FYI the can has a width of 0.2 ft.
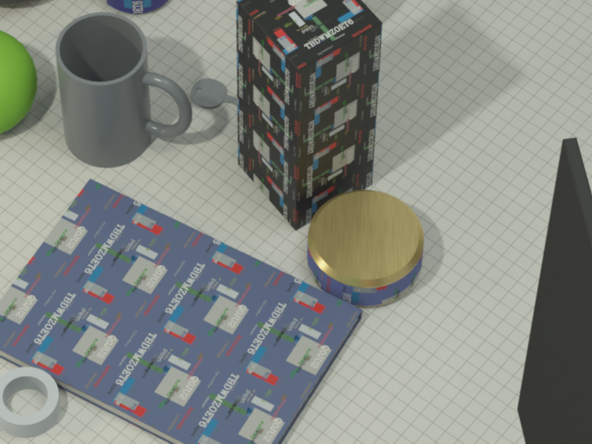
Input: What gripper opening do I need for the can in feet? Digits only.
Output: 0.2
